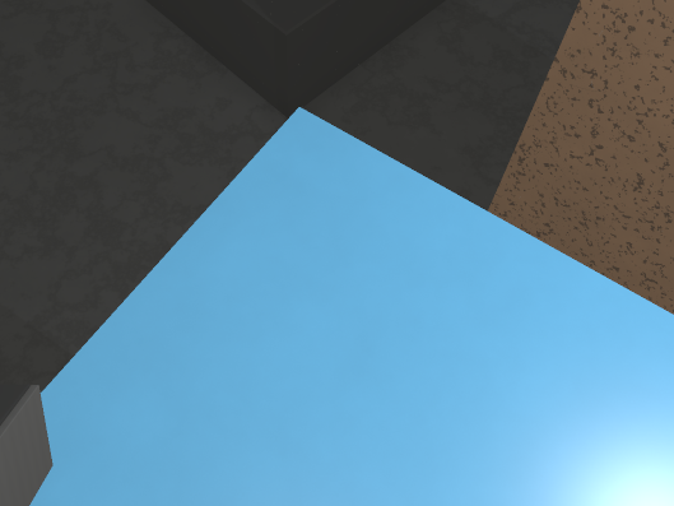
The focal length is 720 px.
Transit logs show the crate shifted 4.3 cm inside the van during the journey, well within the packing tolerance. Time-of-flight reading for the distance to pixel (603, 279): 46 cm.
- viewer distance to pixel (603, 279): 46 cm
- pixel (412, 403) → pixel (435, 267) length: 9.2 cm
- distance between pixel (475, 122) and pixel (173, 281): 119.8 cm
